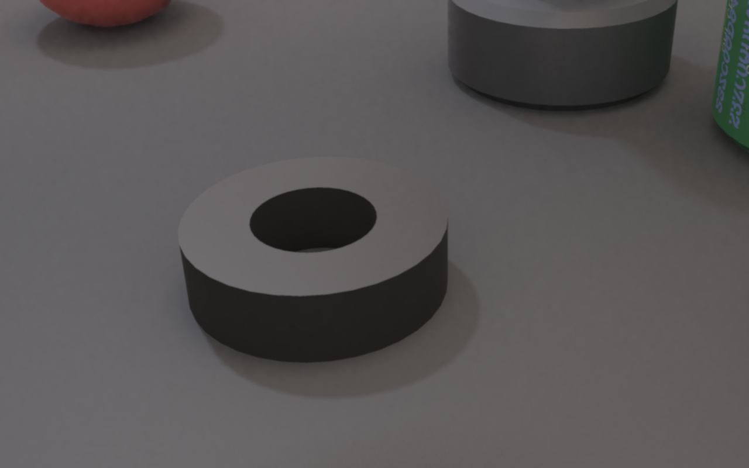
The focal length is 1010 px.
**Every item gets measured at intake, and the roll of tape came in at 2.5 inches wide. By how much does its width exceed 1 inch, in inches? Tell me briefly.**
That would be 1.5 inches.

